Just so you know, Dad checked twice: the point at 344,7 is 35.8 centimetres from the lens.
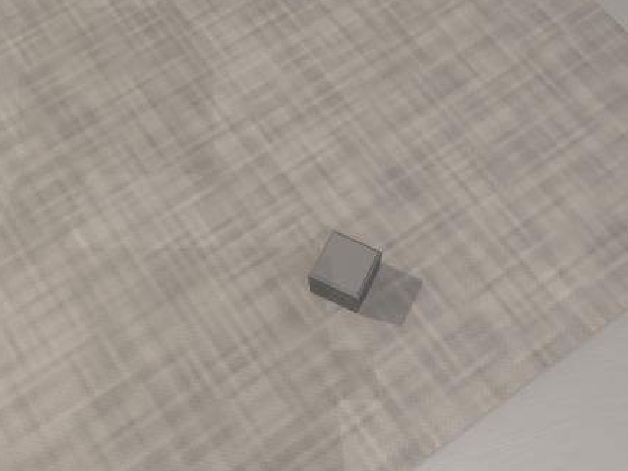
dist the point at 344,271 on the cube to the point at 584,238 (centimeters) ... 10.9
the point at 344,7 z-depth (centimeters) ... 35.8
